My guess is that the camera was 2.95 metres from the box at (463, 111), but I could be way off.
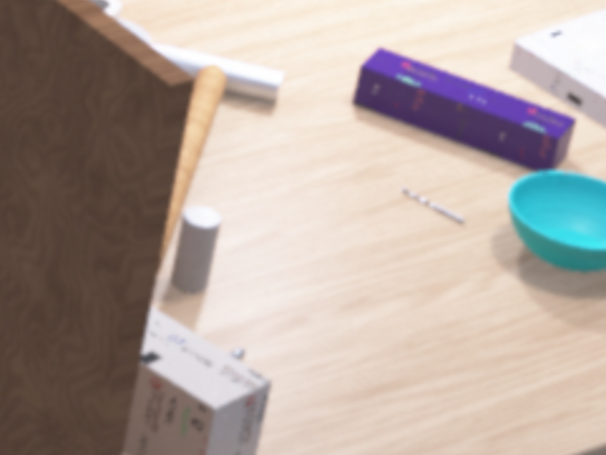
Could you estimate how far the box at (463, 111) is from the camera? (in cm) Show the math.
Physical size ≈ 18.1 cm
Endpoints: (361, 73), (566, 148)
Apparent size = √((566 − 361)² + (148 − 73)²) = 218 px
Focal length ≈ 4080 px
Depth = focal length × physical size / apparent size = 4080 × 18.1 / 218 = 338.8 cm
